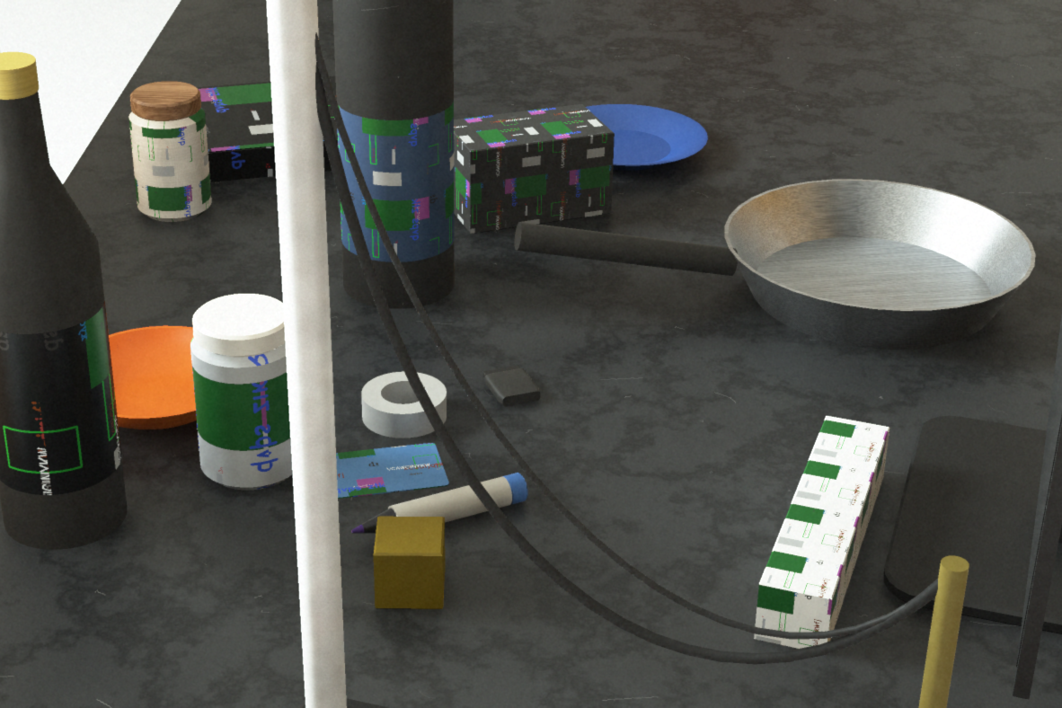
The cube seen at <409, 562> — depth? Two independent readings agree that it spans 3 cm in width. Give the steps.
Real size = 3.0 cm (your figure)
Opposite edges: (374, 562), (444, 562)
Size in pixels = 444 - 374 = 70 px
Focal length ≈ 1820 px
Depth = focal length · real size / size in pixels = 1820 · 3.0 / 70 = 78.0 cm
